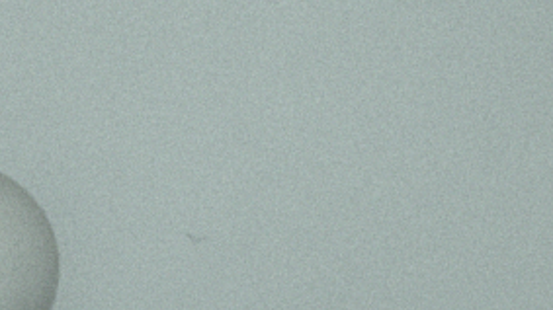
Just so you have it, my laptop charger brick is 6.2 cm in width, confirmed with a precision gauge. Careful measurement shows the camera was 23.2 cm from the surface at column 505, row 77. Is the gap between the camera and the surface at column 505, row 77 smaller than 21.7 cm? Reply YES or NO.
NO
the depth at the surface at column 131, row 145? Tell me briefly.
22.3 cm.
